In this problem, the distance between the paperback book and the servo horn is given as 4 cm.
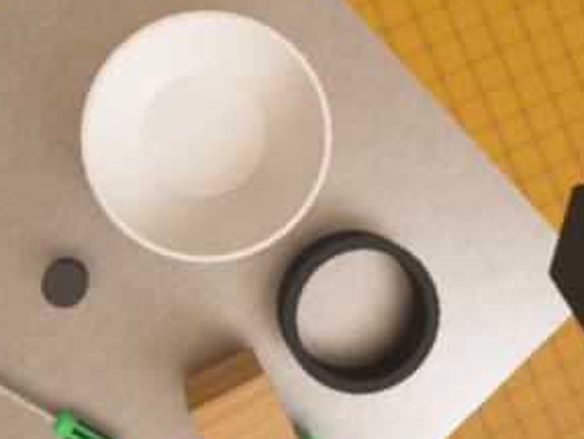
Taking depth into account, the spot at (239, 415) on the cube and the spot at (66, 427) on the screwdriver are 10 cm apart.
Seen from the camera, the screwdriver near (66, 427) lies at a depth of 46 cm.
